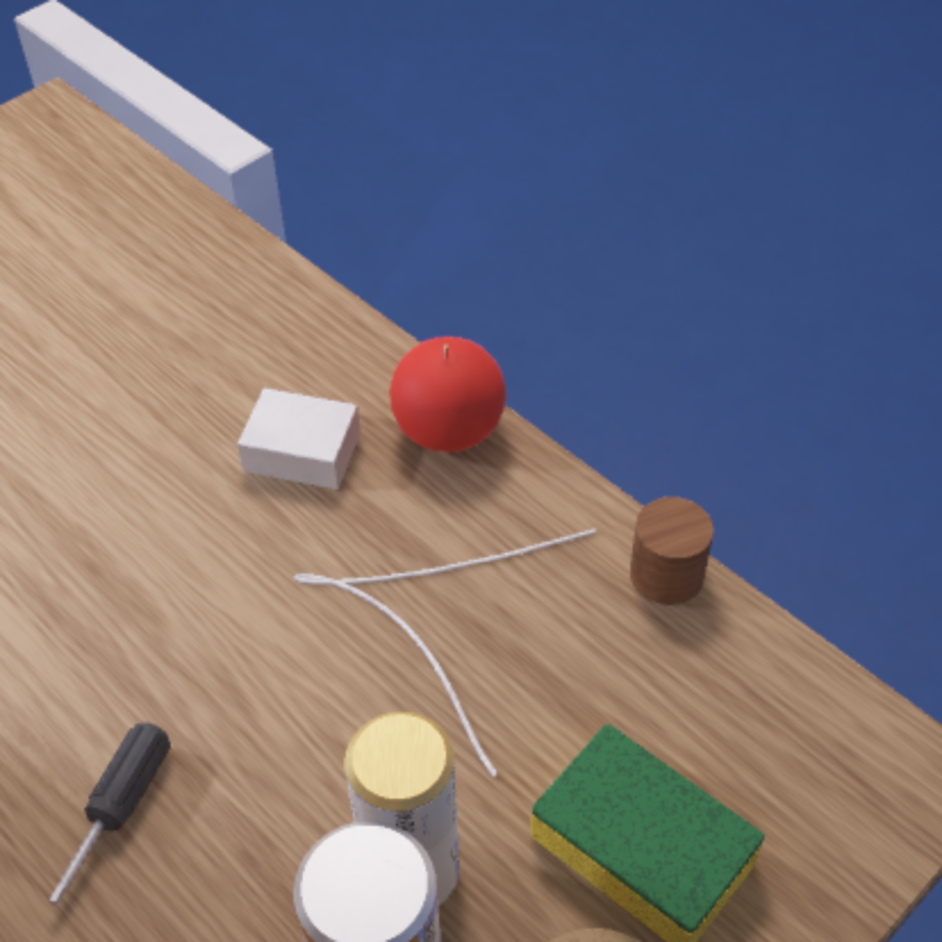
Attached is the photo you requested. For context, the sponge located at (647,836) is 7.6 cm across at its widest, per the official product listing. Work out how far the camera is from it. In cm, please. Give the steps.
Actual size ≈ 7.6 cm (as stated)
Opposite edges: (601, 891), (686, 779)
Apparent size = √((686 - 601)² + (891 - 779)²) = 141 px
Focal length ≈ 1400 px
Depth = focal length × actual size / apparent size = 1400 × 7.6 / 141 = 75.5 cm
